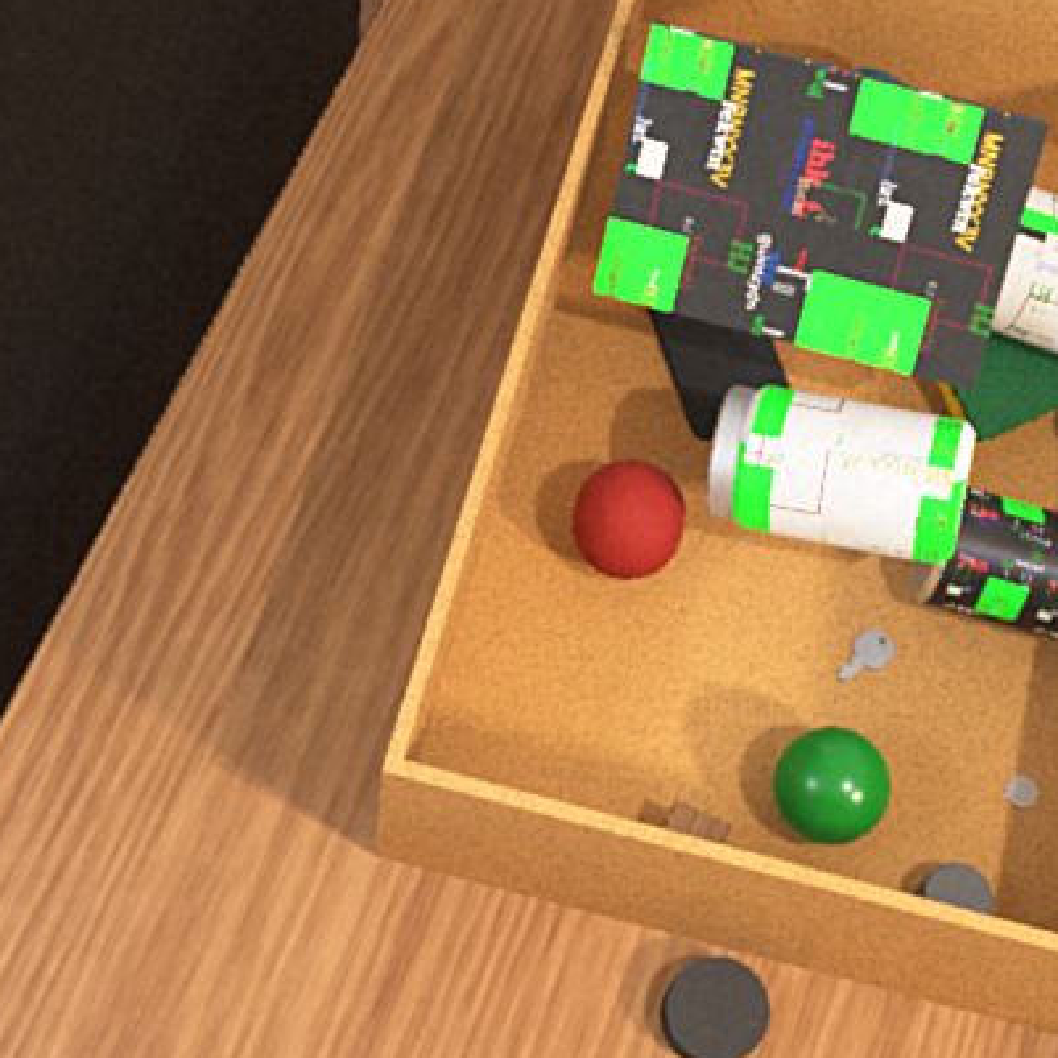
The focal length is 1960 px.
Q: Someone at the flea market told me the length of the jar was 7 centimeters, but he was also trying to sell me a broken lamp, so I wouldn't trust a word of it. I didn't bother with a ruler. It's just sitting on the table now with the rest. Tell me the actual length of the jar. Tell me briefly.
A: close to 14 centimeters
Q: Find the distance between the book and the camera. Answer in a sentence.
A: That's 109 centimeters.
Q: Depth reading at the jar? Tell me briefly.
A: About 106 centimeters from the camera.
